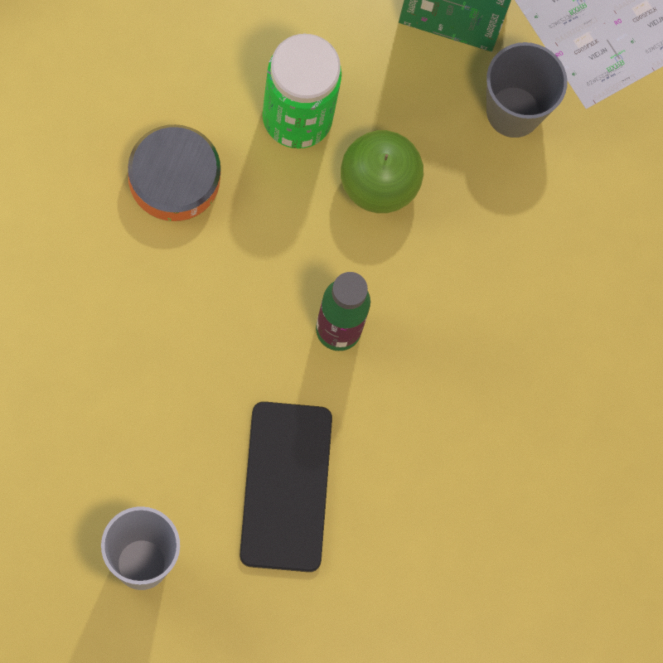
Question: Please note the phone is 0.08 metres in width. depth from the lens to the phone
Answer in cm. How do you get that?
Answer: Actual size = 8.0 cm, as given
Edge pixels: (246, 483), (325, 490)
Size in pixels = sqrt((325 - 246)^2 + (490 - 483)^2) = 79 px
Focal length: about 2250 px
Distance from the camera = focal length * actual size / size in pixels = 2250 * 8.0 / 79 = 227.8 cm
